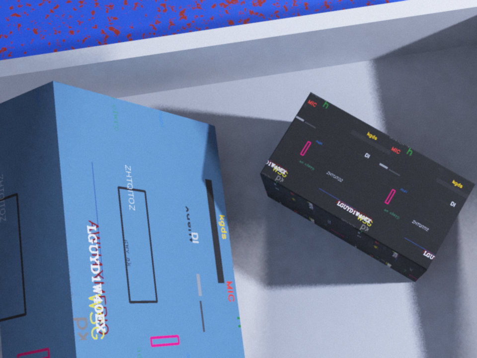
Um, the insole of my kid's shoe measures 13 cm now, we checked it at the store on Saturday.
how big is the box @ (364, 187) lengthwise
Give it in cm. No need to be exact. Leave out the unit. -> 12
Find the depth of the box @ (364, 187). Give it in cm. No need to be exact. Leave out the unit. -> 53
